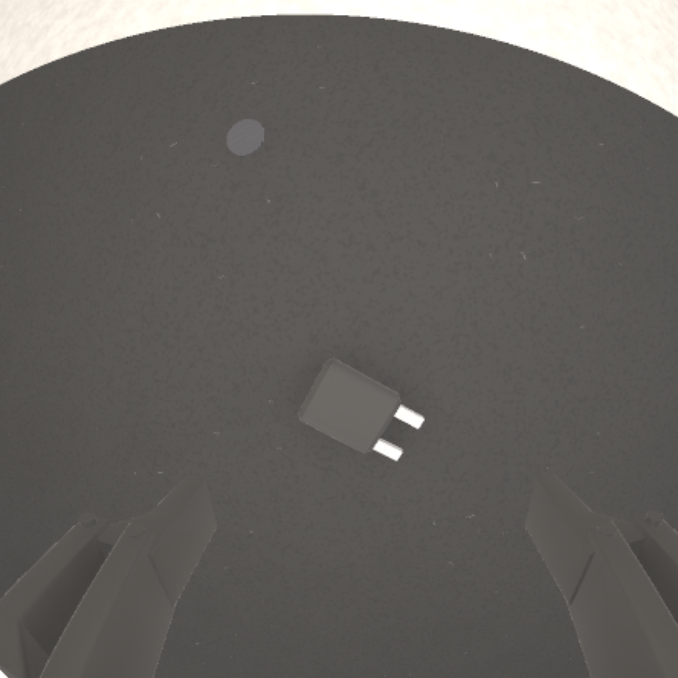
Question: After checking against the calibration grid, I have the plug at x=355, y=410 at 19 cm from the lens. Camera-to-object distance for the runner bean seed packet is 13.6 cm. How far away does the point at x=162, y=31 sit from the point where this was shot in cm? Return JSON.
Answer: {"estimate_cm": 17.3}

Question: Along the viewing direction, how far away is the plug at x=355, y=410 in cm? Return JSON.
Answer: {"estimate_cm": 19}

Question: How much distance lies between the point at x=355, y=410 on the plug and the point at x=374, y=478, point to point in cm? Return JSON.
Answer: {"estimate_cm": 5.3}

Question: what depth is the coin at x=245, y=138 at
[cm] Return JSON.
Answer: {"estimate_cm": 18.1}

